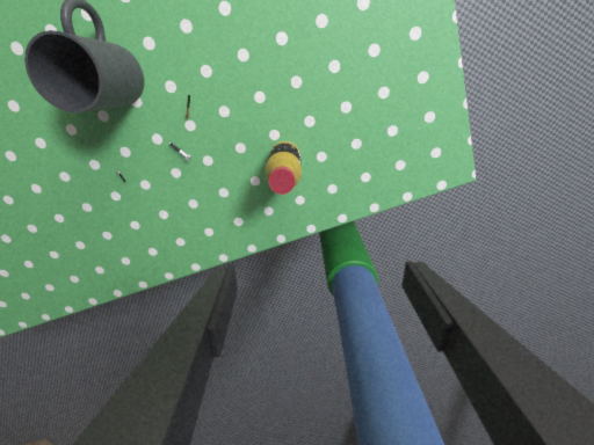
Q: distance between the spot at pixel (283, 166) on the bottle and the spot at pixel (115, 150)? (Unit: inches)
11
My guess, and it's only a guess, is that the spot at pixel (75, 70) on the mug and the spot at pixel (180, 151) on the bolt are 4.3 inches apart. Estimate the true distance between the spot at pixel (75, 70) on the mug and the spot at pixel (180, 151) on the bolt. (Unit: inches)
6
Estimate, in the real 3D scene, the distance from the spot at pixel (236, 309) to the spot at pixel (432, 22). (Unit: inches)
50.3
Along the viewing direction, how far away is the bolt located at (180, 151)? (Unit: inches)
17.4
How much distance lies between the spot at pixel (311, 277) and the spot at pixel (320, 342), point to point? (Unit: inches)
15.3
